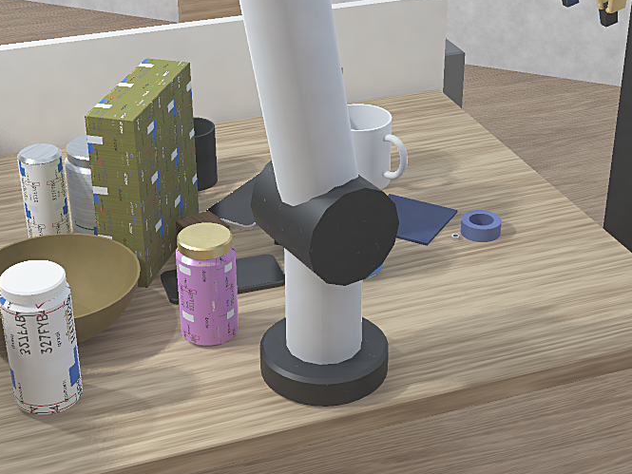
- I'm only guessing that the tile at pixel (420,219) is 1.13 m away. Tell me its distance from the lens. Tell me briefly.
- 1.55 m.
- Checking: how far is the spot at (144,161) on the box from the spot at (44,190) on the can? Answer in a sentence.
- I get 0.16 m.
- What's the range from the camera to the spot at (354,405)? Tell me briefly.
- Maybe 1.22 m.
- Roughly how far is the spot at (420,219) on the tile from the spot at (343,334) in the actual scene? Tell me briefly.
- About 0.38 m, straight-line.
